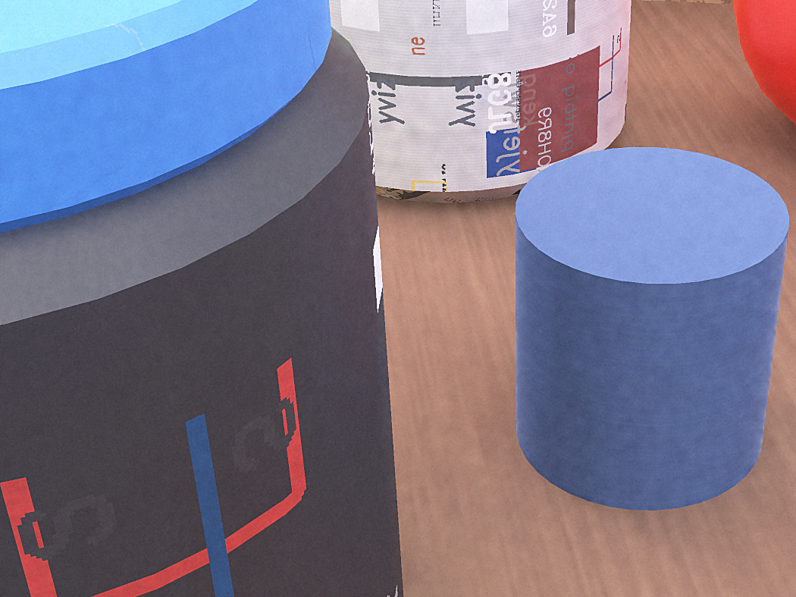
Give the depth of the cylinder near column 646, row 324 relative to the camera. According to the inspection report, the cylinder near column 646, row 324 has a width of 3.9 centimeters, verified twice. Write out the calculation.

Physical size: about 3.9 cm (your figure)
Opposite edges: (515, 328), (775, 328)
Apparent size = 775 - 515 = 260 px
Focal length: about 1380 px
Depth = focal length * physical size / apparent size = 1380 * 3.9 / 260 = 20.7 cm
